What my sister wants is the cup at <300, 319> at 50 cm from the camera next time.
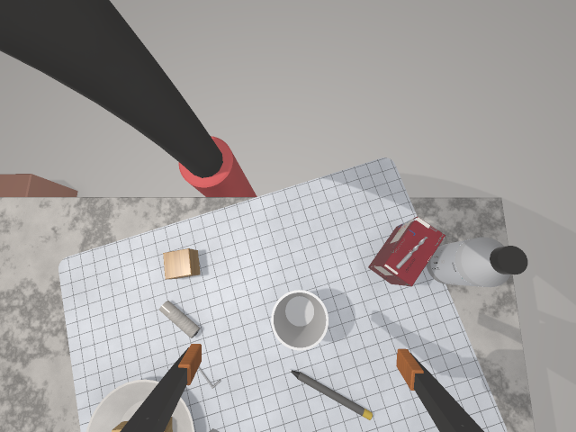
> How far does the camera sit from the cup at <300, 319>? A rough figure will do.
approx. 42 cm
